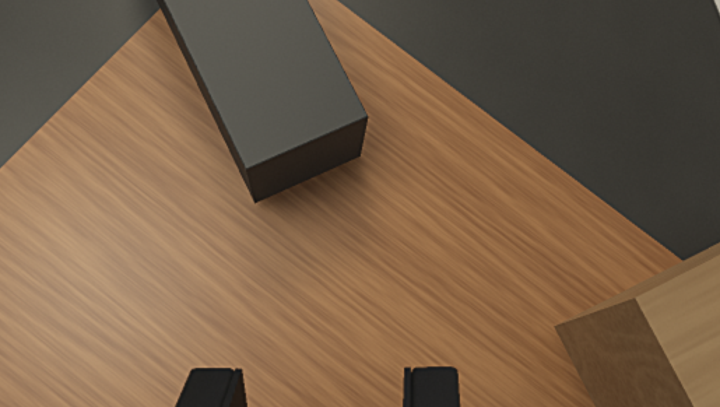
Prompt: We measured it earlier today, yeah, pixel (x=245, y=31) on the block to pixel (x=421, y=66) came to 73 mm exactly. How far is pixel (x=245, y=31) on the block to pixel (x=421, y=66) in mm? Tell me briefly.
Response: According to the information above, 73 mm.

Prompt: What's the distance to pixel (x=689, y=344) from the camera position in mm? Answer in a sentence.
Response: That's 193 mm.

